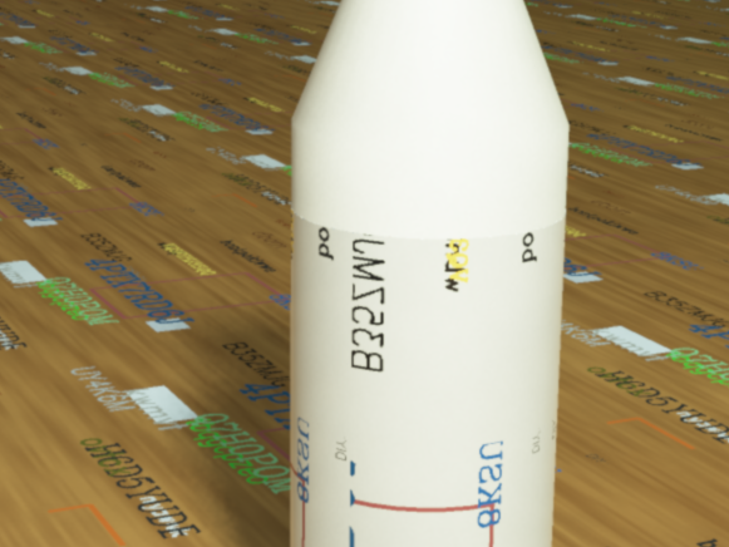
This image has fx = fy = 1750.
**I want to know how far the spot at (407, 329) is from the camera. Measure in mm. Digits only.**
317

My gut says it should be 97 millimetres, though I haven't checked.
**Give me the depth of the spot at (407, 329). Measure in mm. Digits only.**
317

